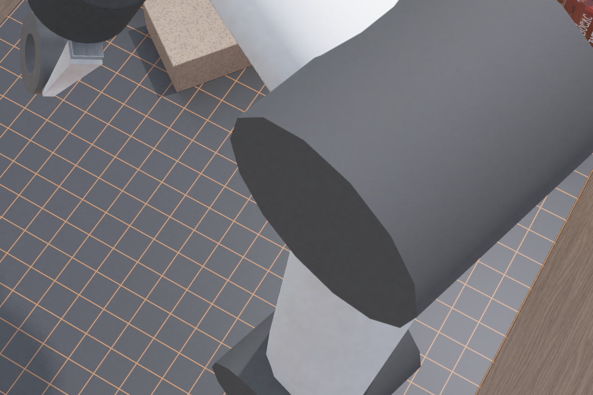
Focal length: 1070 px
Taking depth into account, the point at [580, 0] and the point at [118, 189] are 0.496 m apart.
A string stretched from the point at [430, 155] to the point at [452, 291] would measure 0.657 m.
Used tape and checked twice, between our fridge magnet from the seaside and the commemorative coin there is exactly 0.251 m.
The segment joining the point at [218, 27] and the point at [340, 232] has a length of 0.722 m.
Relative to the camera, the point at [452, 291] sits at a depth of 1.038 m.
